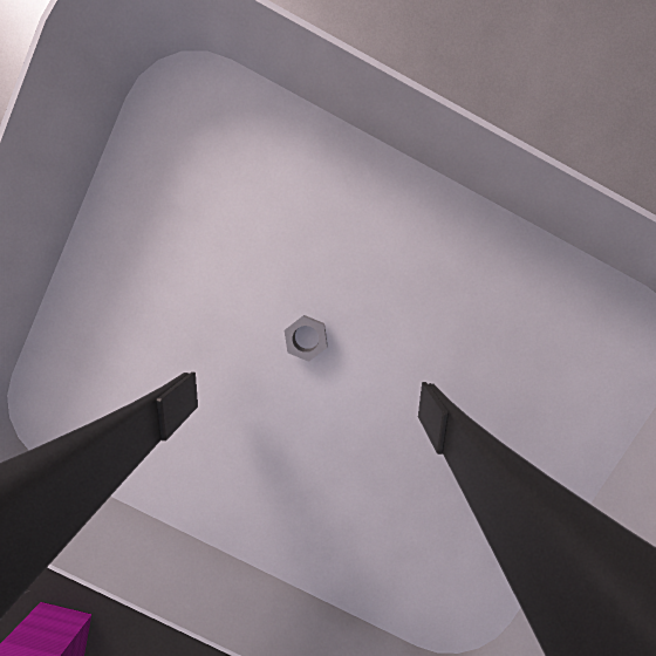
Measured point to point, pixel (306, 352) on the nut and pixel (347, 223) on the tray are 6.6cm apart.
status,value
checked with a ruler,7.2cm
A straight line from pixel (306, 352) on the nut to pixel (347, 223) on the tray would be 7.2cm long.
